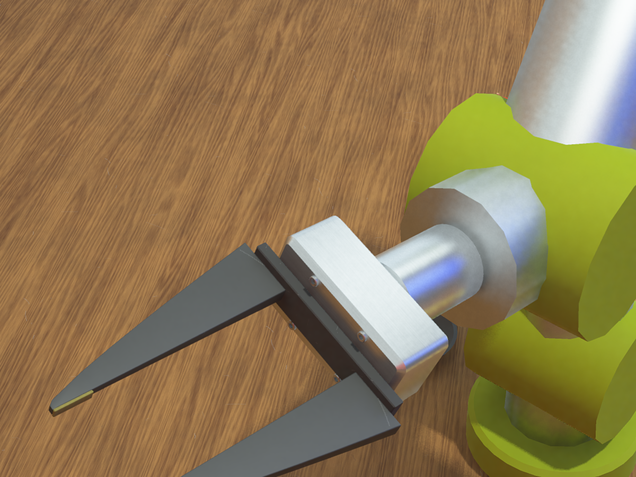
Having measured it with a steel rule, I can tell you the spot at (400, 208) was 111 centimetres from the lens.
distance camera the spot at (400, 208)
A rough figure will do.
111 centimetres
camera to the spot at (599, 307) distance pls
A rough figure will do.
58 centimetres
